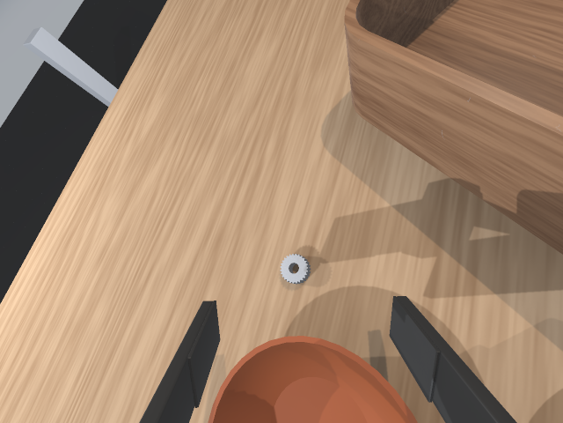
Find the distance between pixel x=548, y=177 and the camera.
Roughly 0.106 m from the viewpoint.
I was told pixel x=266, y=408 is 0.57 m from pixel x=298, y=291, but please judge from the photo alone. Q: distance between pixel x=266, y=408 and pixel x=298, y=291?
I'd say 0.074 m.
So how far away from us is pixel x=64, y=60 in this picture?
Maybe 1.623 m.
